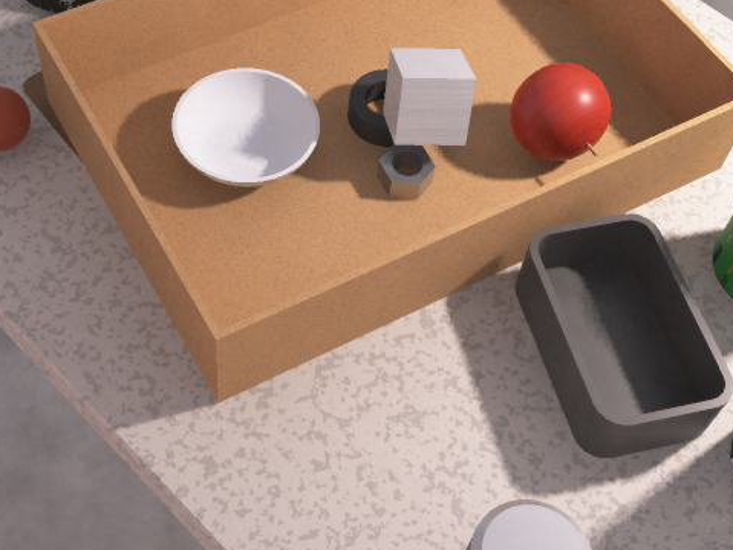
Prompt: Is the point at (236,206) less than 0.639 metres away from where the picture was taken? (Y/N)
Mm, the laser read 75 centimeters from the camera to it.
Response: N

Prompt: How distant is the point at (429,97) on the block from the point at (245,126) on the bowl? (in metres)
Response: 0.134 metres

